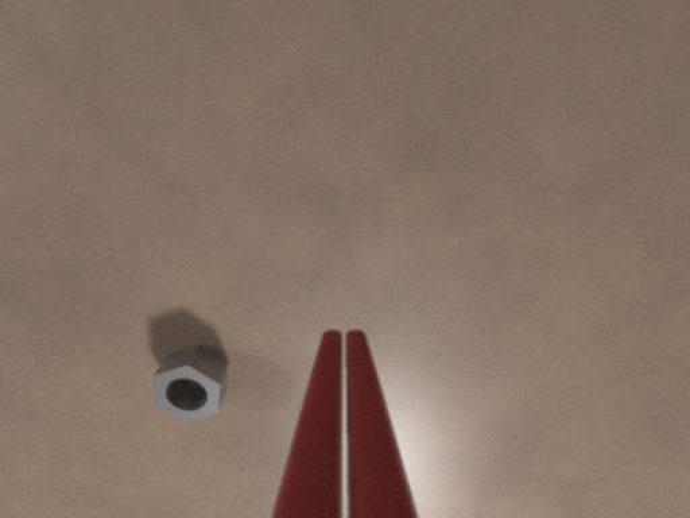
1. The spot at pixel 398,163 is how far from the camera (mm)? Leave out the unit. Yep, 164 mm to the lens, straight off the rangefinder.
164
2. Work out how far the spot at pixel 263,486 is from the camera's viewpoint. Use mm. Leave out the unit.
240
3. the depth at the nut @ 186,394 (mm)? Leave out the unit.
203
